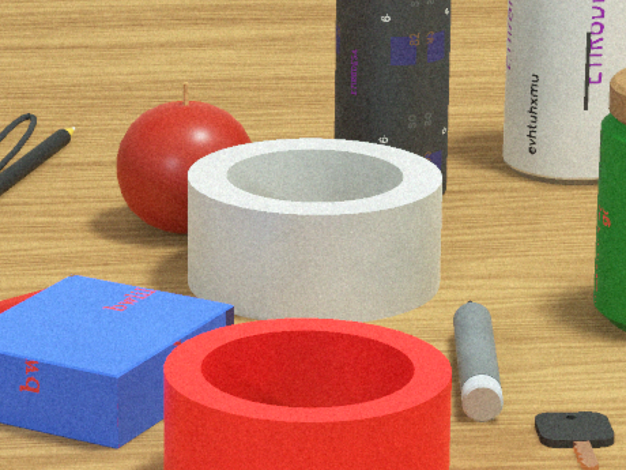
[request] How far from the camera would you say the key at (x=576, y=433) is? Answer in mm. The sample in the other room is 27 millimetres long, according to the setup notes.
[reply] 1115
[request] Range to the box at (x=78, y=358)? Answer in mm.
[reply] 1110
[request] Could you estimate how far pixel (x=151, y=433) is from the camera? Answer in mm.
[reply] 1119
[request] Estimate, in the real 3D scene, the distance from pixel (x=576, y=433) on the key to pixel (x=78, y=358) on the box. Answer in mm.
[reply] 189
